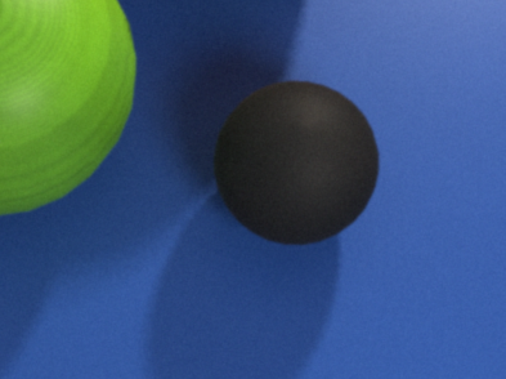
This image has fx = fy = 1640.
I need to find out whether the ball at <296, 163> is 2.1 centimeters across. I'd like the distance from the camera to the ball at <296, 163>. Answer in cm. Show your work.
True size ≈ 3.9 cm
Edges: (214, 163), (377, 163)
Apparent size = 377 - 214 = 163 px
Distance = focal length · true size / apparent size = 1640 · 3.9 / 163 = 39.2 cm
